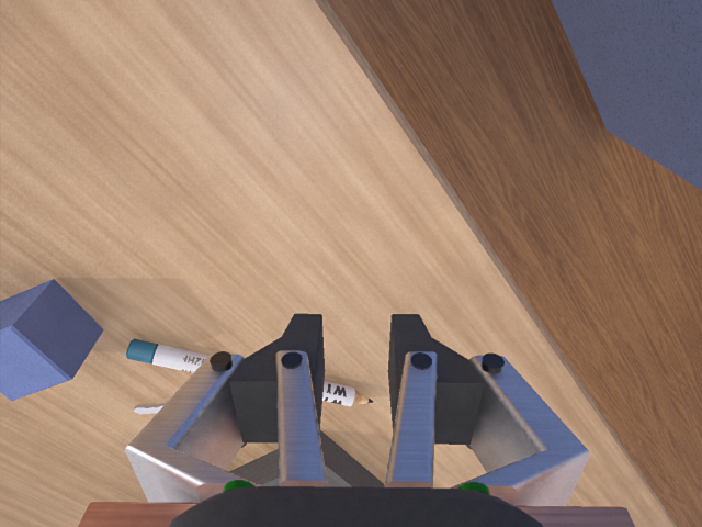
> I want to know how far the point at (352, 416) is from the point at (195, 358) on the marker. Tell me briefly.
That's roughly 11 centimetres.
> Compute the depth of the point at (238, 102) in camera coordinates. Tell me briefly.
Roughly 19 centimetres.
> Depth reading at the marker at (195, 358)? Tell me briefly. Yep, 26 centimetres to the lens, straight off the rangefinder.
26 centimetres.
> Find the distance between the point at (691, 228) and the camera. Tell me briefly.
113.5 centimetres.
